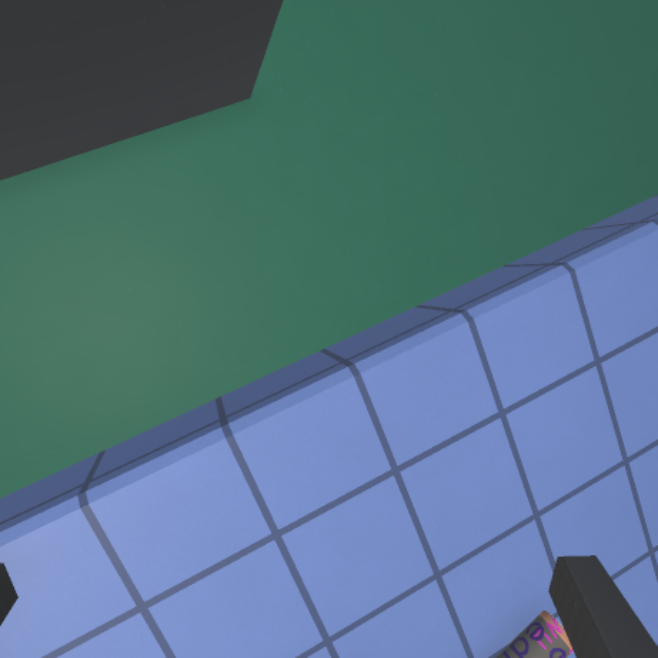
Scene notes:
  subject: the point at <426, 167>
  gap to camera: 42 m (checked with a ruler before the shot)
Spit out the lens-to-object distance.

About 42 inches, going by the photo. Is 42 m a typo?

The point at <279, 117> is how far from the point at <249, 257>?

about 11 inches

